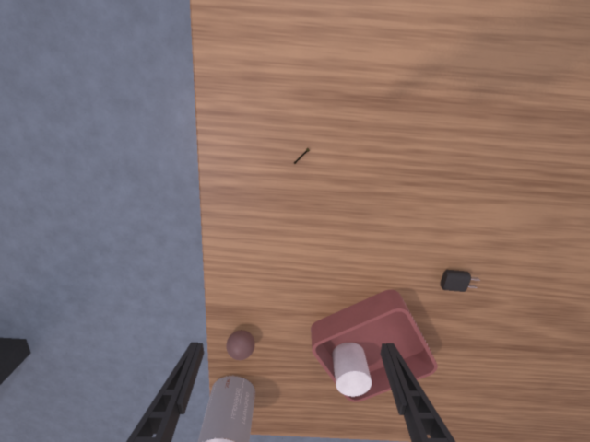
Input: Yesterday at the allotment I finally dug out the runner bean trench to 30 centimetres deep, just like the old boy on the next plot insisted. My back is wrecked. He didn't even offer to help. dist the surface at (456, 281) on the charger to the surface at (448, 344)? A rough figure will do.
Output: 14 centimetres
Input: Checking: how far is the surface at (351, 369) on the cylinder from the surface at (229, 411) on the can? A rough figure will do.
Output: 19 centimetres
